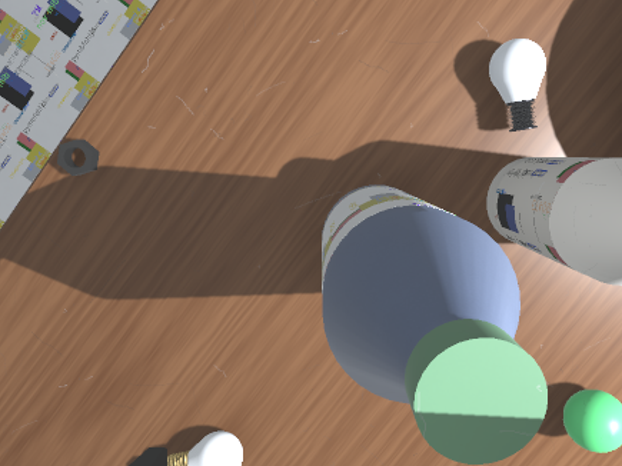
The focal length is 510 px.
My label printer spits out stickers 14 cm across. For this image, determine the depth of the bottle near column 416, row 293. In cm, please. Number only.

14.1

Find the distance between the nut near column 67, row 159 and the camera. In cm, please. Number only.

32.1

